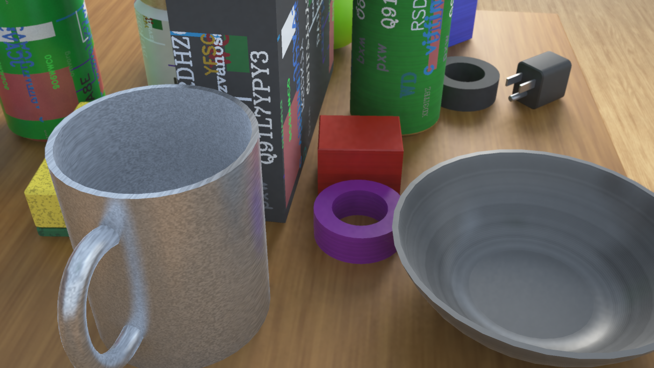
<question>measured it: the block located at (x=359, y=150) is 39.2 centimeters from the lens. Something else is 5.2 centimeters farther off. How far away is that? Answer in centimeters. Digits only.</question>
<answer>44.4</answer>
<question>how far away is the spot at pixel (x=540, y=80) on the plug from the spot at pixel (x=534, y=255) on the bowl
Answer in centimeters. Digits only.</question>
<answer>16.8</answer>
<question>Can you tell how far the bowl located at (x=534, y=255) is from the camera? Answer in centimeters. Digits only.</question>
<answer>36.7</answer>
